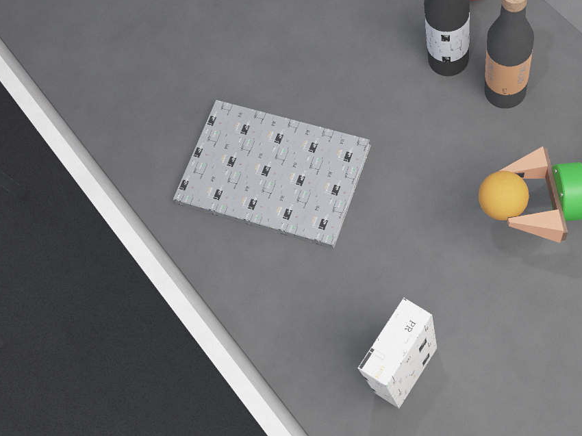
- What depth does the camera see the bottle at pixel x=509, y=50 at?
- 1.027 m
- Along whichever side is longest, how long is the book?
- 0.24 m
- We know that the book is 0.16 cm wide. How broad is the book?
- I think there's been a mix-up: it looks like 0.164 m, not 0.16 cm.
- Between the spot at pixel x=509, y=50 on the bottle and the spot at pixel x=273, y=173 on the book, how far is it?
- 0.364 m
